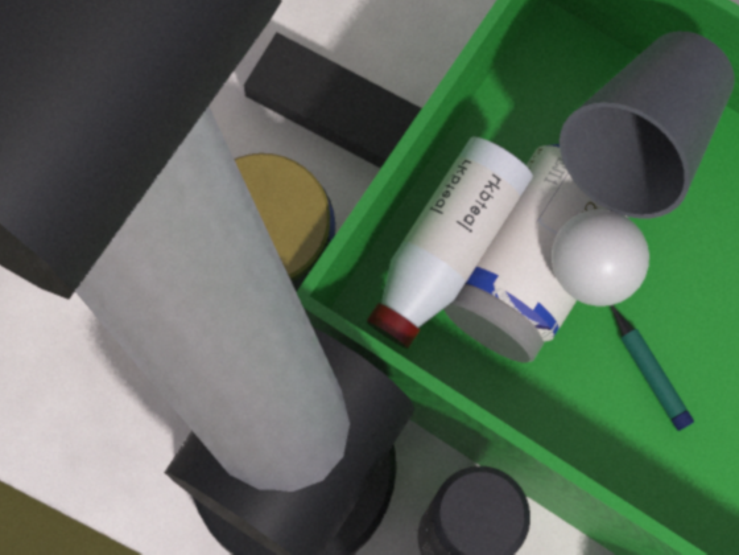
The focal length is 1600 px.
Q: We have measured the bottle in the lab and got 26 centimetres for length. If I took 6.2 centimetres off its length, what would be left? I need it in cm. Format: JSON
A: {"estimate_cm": 19.8}
